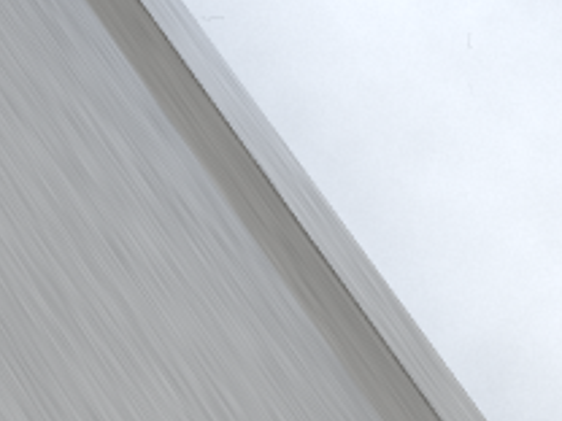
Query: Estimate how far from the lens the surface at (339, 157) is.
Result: 219 mm.
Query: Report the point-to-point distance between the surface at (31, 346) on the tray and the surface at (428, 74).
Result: 107 mm.
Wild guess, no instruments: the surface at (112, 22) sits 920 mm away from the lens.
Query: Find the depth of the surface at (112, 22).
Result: 234 mm.
